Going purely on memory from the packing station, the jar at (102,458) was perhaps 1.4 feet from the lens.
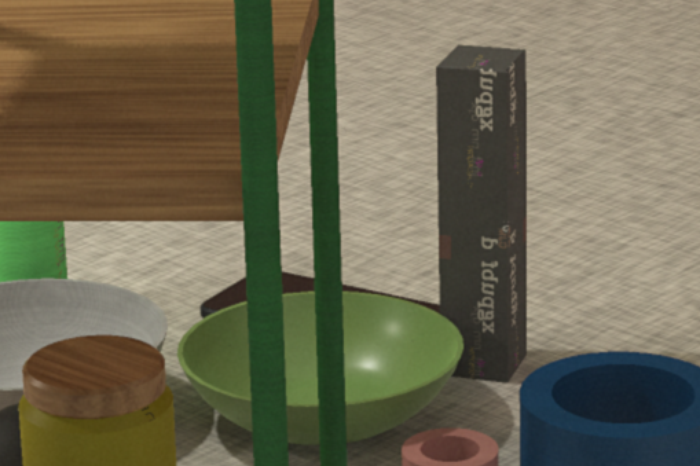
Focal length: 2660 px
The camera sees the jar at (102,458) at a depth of 4 feet.
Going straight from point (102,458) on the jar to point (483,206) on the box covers 1.2 feet.
